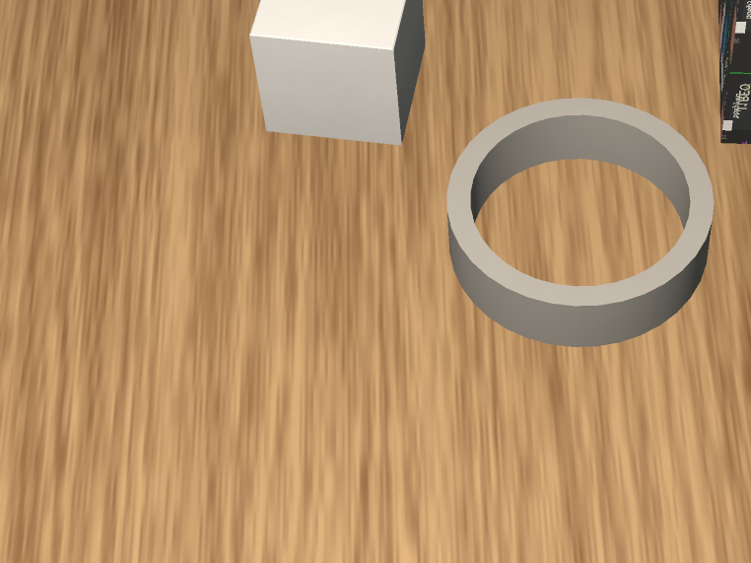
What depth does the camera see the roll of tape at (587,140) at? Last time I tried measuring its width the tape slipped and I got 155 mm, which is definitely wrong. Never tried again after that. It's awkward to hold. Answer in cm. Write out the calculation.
Actual size ≈ 9.0 cm
Edge pixels: (447, 222), (711, 222)
Apparent size = 711 − 447 = 264 px
Focal length ≈ 1840 px
Distance = focal length × actual size ÷ apparent size = 1840 × 9.0 ÷ 264 = 62.7 cm
